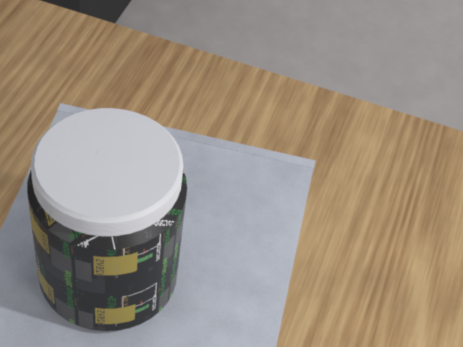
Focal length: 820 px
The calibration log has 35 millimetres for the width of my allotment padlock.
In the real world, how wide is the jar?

Approx. 81 millimetres.

